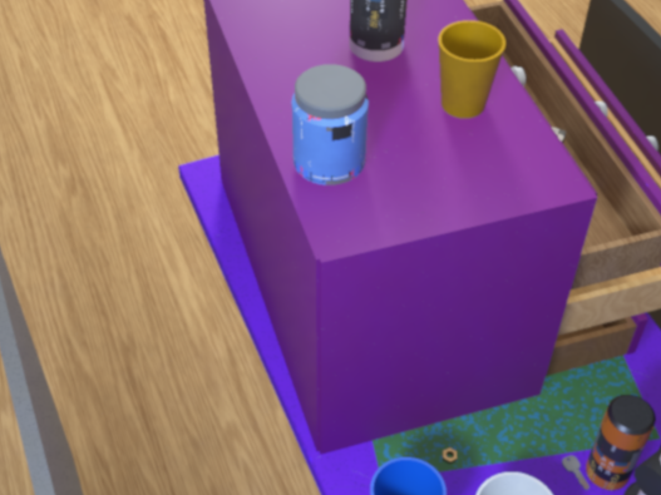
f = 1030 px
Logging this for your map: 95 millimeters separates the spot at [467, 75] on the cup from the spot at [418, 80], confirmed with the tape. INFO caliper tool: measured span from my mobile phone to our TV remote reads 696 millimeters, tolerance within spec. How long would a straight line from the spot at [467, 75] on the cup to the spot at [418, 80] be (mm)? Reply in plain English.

Straight line: 95 millimeters.

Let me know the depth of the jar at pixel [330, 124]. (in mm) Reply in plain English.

Depth: 890 millimeters.

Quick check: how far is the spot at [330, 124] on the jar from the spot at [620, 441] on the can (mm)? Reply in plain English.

439 millimeters

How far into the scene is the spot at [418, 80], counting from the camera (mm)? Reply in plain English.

Depth: 1051 millimeters.

